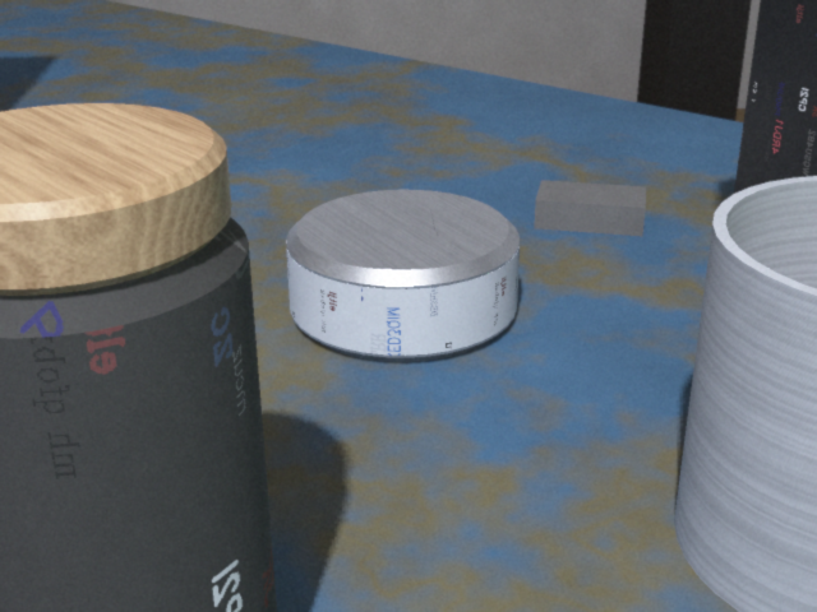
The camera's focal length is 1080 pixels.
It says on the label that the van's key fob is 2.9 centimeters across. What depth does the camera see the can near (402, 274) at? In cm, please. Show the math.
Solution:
Real size ≈ 8.1 cm
Opposite edges: (289, 276), (517, 276)
Apparent size = 517 - 289 = 228 px
Distance from the camera = focal length · real size / apparent size = 1080 · 8.1 / 228 = 38.4 cm
